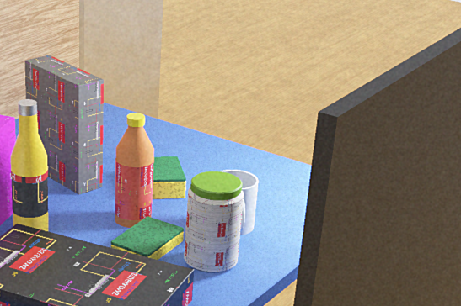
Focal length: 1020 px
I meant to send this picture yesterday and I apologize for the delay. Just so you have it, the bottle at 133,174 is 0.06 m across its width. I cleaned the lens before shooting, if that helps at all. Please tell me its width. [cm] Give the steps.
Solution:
Actual size = 6.0 cm (from the question)
There's nothing to calculate: the width is 6.0 cm.
